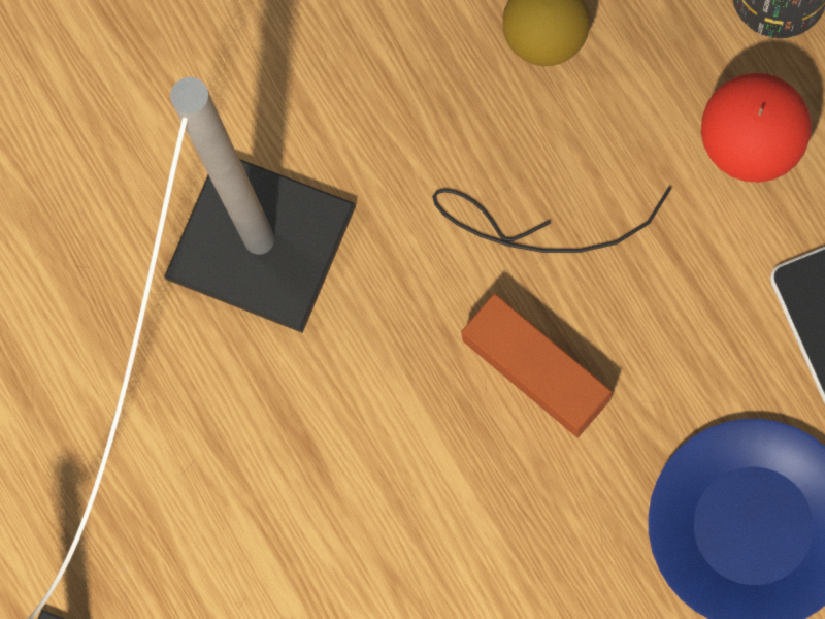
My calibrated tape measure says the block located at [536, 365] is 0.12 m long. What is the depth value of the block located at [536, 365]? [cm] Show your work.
Actual span = 12.0 cm (from the question)
Opposite edges: (475, 315), (596, 416)
Span in pixels = √((596 − 475)² + (416 − 315)²) = 158 px
Focal length ≈ 2590 px
Distance from the camera = focal length × actual span / span in pixels = 2590 × 12.0 / 158 = 196.7 cm
